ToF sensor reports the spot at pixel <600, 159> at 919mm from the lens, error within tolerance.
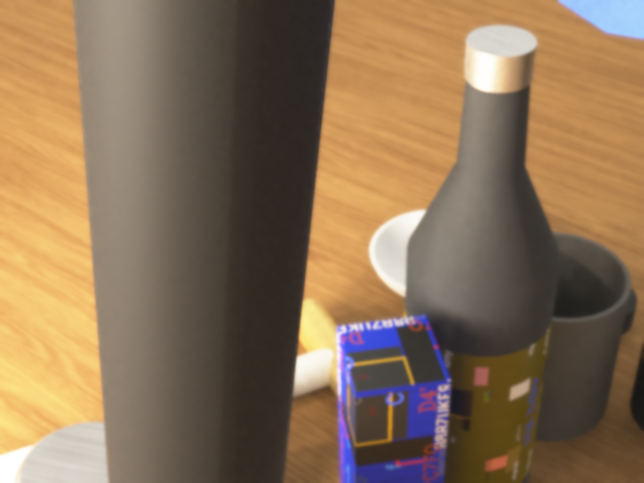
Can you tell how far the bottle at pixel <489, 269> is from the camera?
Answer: It's 484mm away.
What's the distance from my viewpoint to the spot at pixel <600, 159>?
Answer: I'll go with the given 919mm.
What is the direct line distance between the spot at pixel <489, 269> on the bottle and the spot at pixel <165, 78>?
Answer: 291mm
